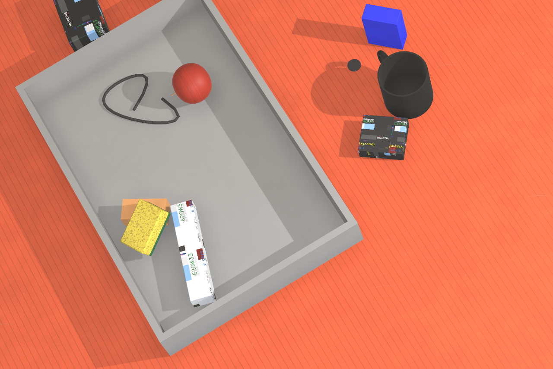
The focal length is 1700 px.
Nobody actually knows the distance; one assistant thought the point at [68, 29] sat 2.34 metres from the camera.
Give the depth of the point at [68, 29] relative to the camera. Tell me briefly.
I'd estimate 3.26 metres.

